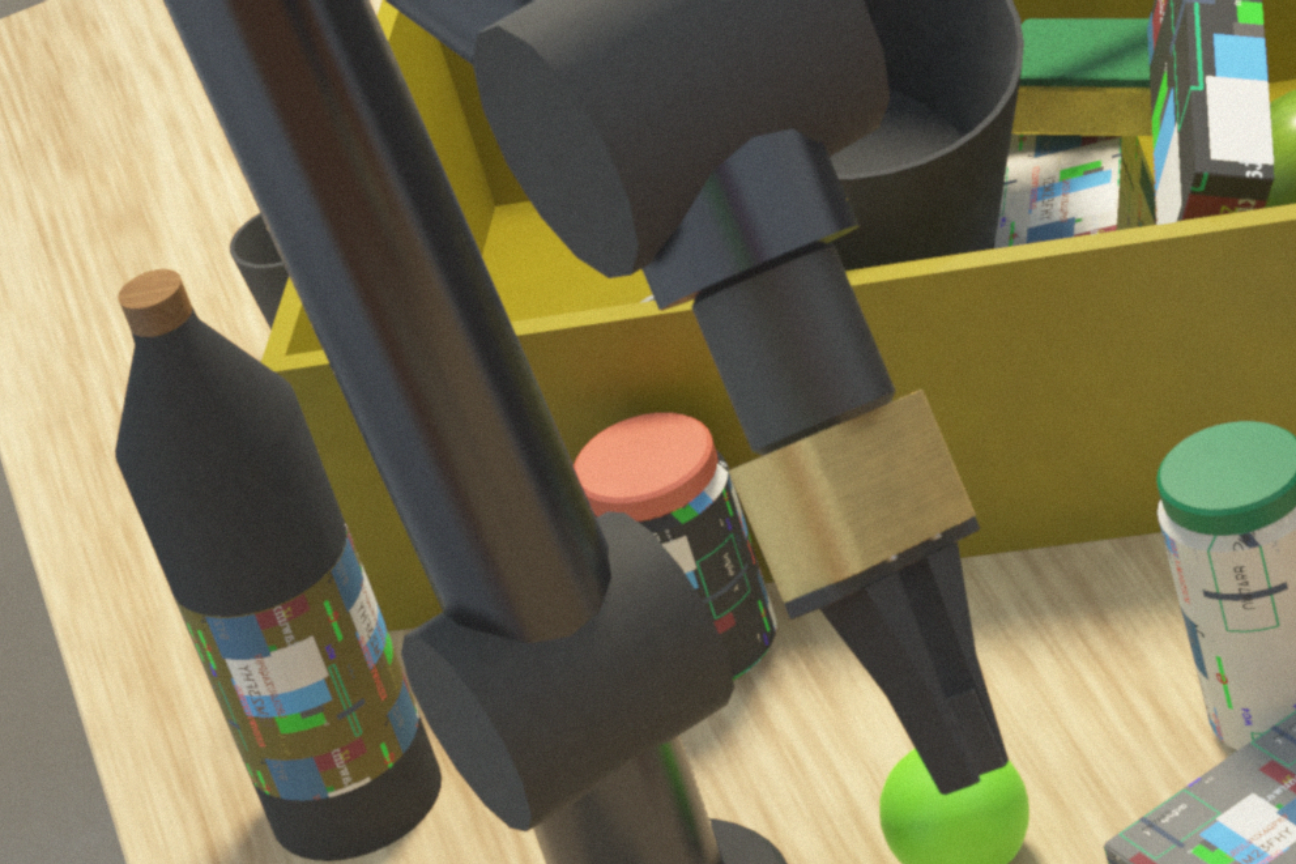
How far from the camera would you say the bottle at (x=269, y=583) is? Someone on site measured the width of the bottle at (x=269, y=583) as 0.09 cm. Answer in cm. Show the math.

0.09 cm can't be right, so I'll go by the picture.
Real size ≈ 8.6 cm
Edge pixels: (174, 597), (345, 525)
Size in pixels = √((345 − 174)² + (597 − 525)²) = 186 px
Focal length ≈ 4130 px
Depth = focal length × real size / size in pixels = 4130 × 8.6 / 186 = 191.0 cm
